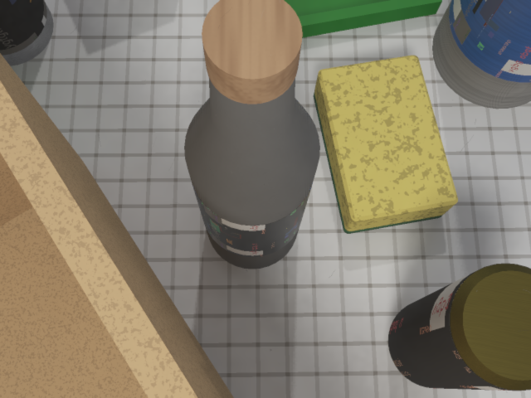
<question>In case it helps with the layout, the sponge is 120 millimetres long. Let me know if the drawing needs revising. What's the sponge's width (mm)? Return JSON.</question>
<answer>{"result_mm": 80}</answer>
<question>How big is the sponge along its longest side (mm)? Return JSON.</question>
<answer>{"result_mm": 120}</answer>
